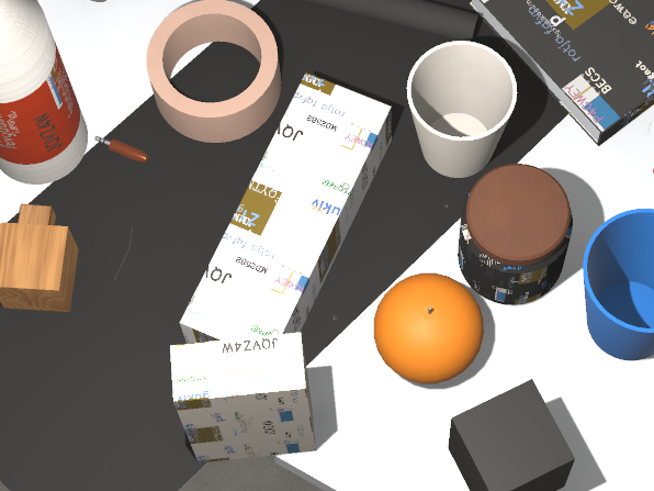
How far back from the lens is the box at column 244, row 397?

1.2 m

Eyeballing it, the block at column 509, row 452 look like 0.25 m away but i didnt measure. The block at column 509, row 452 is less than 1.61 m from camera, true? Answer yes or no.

yes

